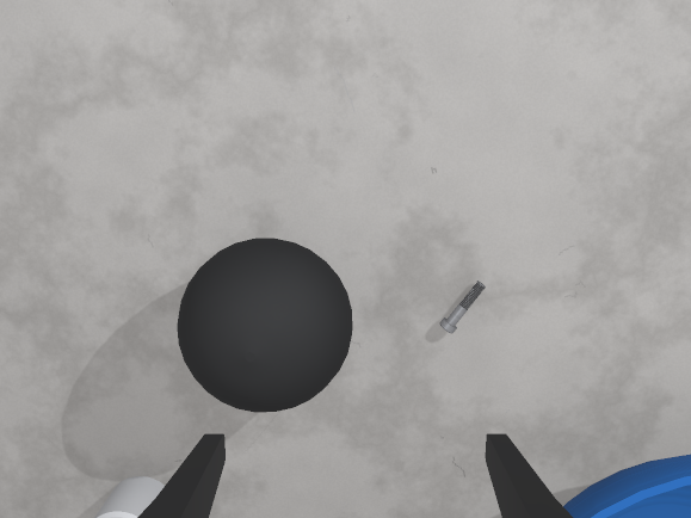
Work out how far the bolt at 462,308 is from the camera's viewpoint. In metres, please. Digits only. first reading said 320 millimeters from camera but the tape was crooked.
0.231
